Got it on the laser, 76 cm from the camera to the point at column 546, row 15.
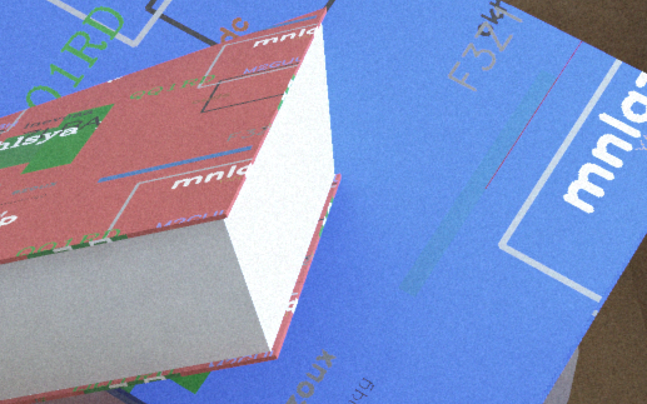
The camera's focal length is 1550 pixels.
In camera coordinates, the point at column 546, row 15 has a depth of 76 cm.
